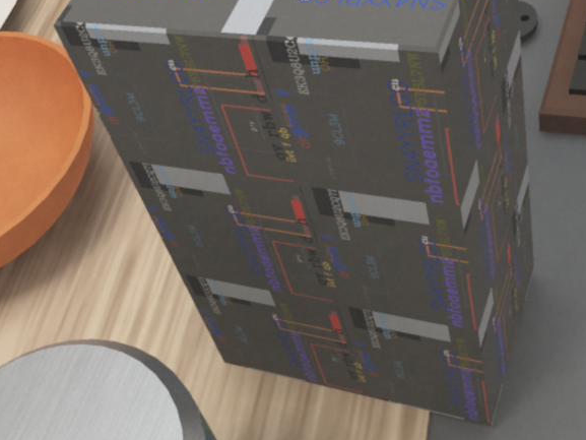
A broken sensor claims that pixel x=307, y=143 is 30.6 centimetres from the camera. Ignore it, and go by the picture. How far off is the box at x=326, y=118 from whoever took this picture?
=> 23.3 centimetres
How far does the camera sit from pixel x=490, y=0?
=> 24 centimetres
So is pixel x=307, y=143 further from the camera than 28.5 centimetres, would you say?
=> no
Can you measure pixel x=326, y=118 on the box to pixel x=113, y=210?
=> 20.9 centimetres
